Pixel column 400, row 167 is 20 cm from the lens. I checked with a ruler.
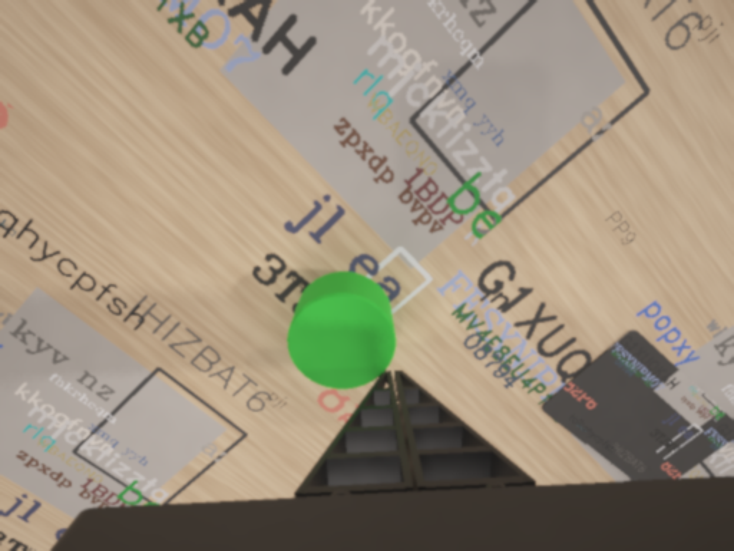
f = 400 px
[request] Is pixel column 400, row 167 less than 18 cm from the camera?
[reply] No
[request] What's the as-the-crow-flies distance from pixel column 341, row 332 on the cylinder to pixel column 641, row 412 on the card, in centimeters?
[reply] 20 cm
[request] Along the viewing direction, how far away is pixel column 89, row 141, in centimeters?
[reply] 19 cm
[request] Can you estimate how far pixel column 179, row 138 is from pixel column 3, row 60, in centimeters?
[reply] 8 cm
